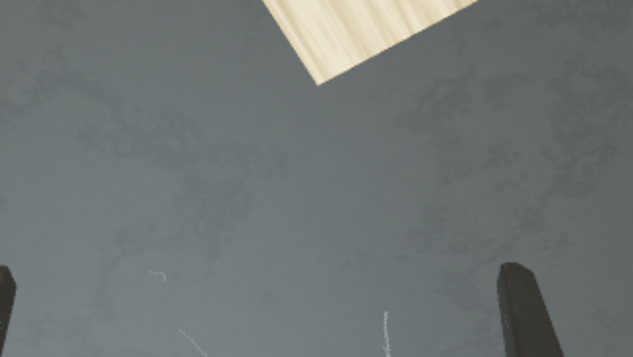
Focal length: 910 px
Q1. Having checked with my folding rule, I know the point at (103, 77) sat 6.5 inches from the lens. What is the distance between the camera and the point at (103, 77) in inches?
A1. 6.5

